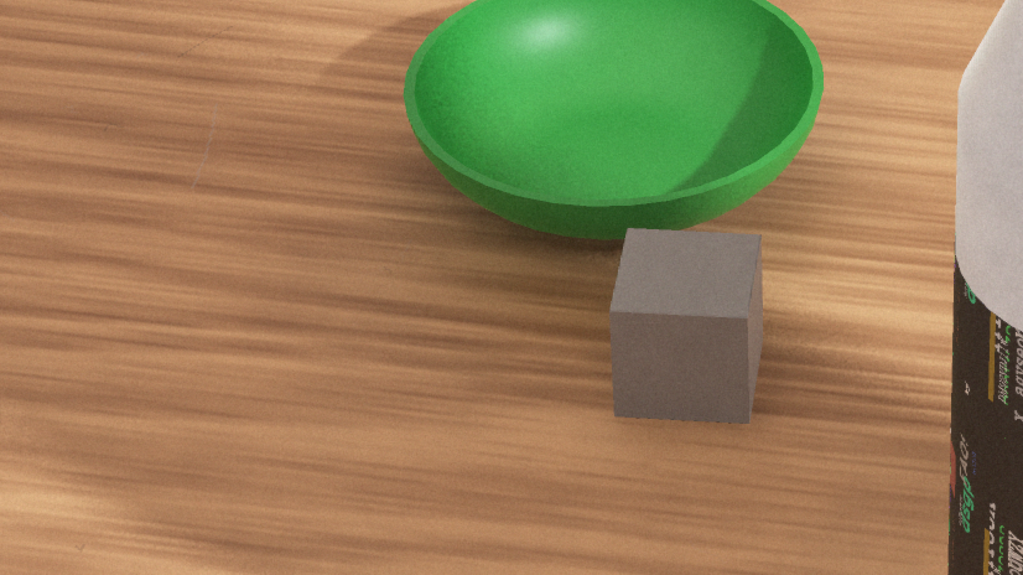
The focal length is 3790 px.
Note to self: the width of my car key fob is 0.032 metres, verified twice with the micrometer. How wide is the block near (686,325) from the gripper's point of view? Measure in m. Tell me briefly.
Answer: Roughly 0.04 metres.
